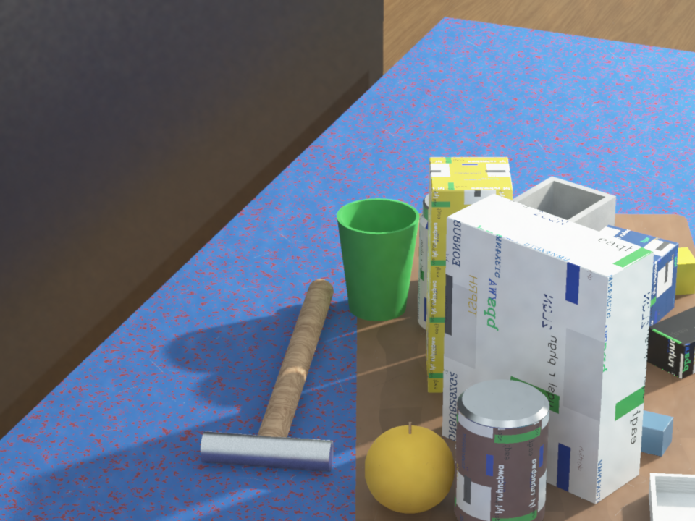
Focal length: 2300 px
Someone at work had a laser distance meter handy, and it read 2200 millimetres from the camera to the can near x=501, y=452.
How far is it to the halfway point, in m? 1.1 m
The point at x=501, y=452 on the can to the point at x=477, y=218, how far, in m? about 0.25 m
